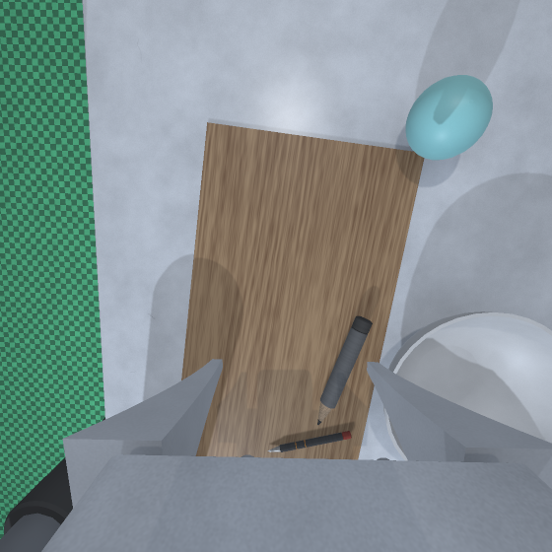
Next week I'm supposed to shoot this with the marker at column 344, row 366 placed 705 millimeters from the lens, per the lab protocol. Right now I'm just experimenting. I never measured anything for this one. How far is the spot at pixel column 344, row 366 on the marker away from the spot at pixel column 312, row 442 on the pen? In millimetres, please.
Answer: 95
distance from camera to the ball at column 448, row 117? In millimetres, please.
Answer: 182
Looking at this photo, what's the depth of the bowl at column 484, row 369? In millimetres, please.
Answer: 256
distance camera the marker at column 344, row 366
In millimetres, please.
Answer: 250
